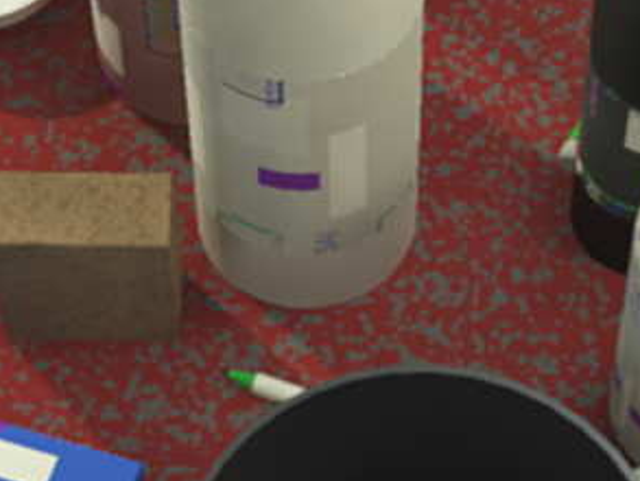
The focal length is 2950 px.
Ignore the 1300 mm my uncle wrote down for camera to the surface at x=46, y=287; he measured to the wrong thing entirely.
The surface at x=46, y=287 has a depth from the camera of 1124 mm.
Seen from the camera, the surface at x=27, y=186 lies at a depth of 1111 mm.
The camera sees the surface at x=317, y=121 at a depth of 1055 mm.
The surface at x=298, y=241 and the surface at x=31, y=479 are 136 mm apart.
